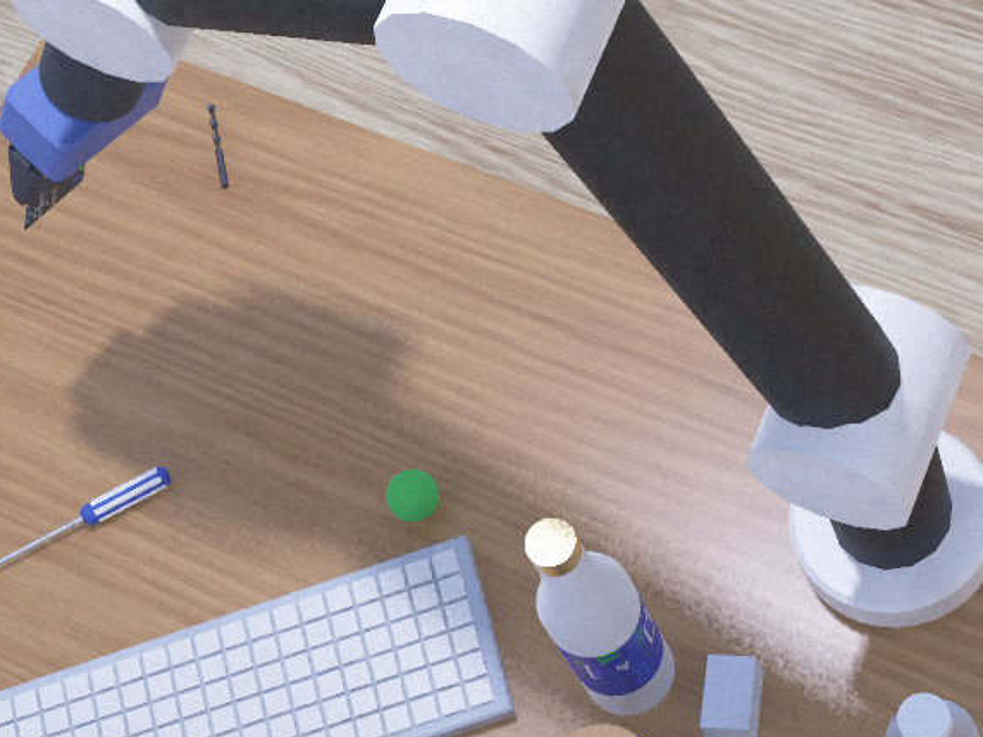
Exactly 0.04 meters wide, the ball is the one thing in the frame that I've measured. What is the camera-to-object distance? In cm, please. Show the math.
Actual span ≈ 4.0 cm (your figure)
Edges: (386, 495), (438, 495)
Span in pixels = 438 - 386 = 52 px
Focal length ≈ 2750 px
Distance from the camera = focal length × actual span / span in pixels = 2750 × 4.0 / 52 = 211.5 cm
